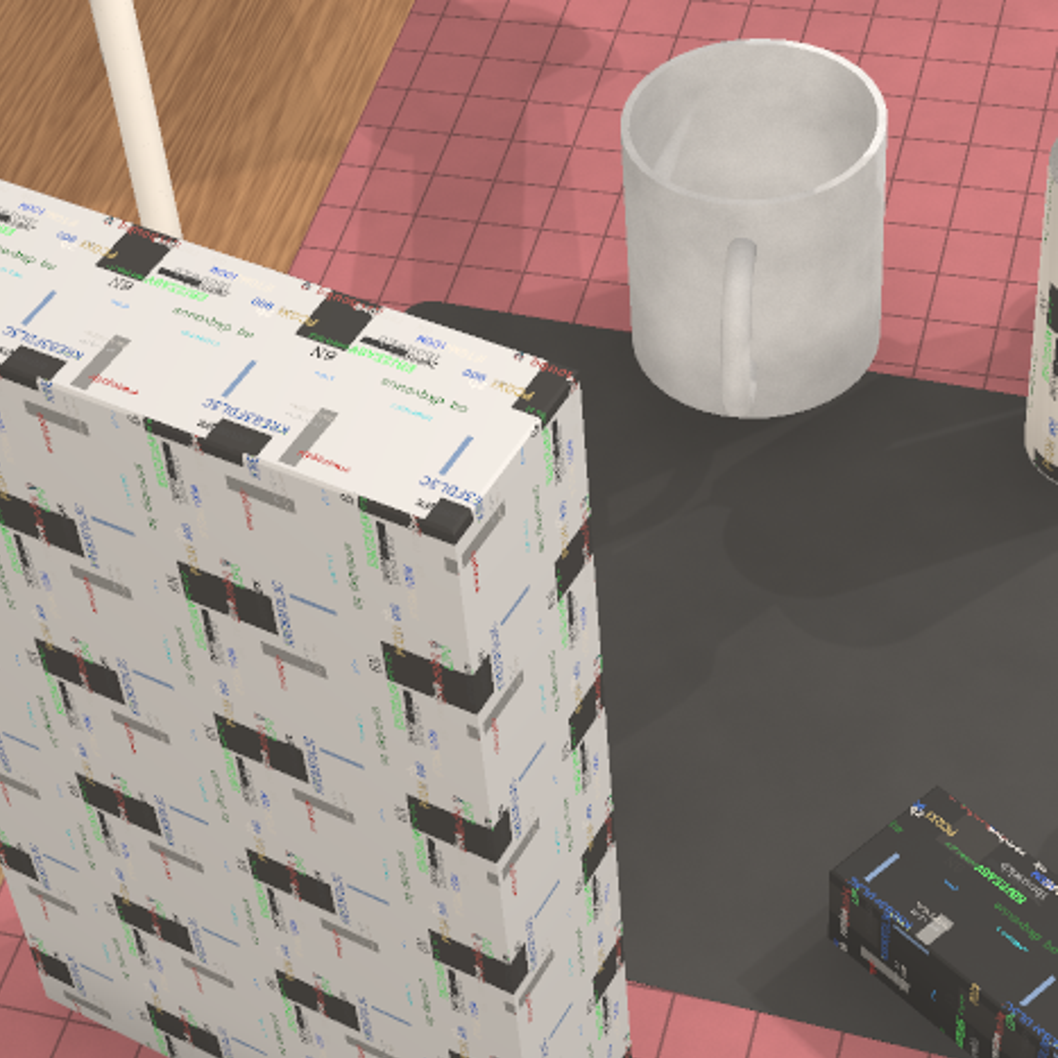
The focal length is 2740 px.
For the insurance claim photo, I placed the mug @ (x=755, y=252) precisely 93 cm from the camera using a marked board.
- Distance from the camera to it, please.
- 93 cm
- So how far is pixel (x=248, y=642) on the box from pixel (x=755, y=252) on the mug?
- 35.4 cm
